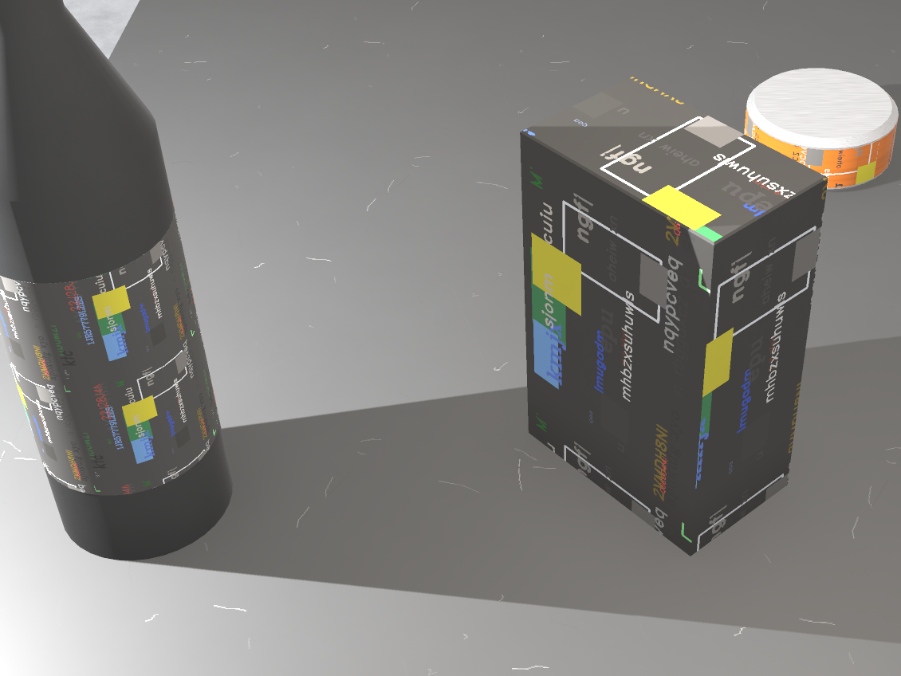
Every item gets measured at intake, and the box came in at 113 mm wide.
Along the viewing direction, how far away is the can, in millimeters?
769 mm.
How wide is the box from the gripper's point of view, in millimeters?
113 mm.
